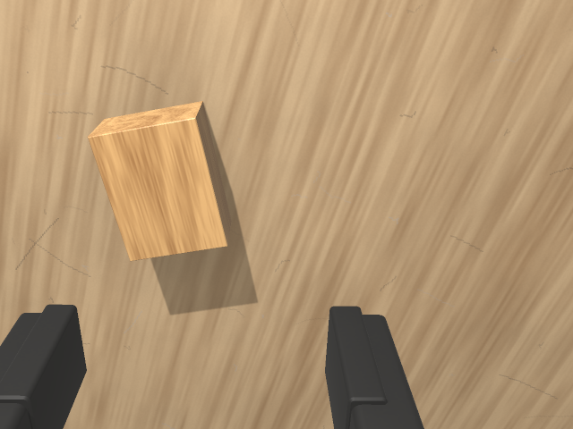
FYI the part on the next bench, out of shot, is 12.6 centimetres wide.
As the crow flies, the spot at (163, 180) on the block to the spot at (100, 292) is 9.2 centimetres.
